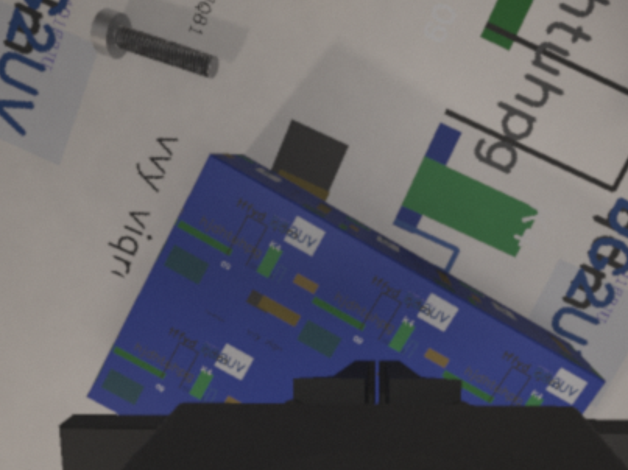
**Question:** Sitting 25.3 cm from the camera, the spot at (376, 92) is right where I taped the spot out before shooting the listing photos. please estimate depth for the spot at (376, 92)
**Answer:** 25.3 cm.

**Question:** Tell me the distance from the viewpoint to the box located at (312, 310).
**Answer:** 22.3 cm.

